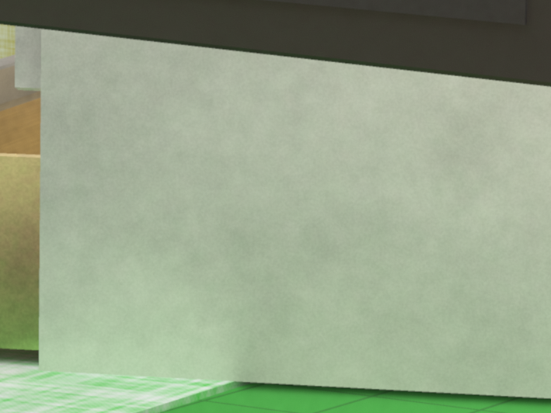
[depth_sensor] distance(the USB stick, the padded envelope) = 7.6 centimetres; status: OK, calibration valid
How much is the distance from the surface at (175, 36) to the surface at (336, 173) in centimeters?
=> Approx. 36.9 centimetres
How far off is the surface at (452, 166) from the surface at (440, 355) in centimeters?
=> Approx. 6.4 centimetres
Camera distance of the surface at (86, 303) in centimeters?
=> Approx. 114.2 centimetres
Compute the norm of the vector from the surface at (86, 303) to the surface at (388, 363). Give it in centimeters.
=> Approx. 10.6 centimetres
